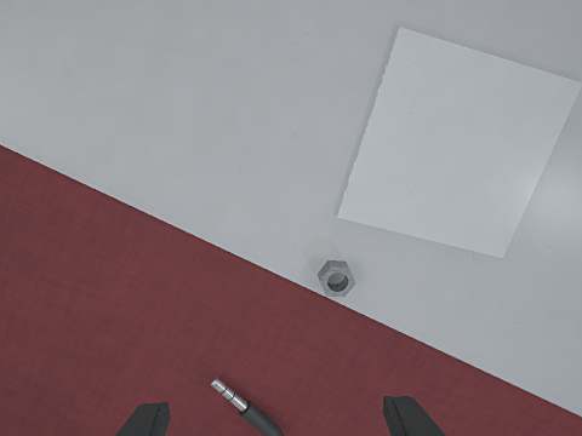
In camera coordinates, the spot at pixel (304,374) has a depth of 0.312 m.
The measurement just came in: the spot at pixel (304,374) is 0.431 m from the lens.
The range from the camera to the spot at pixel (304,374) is 0.431 m.
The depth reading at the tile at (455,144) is 0.372 m.
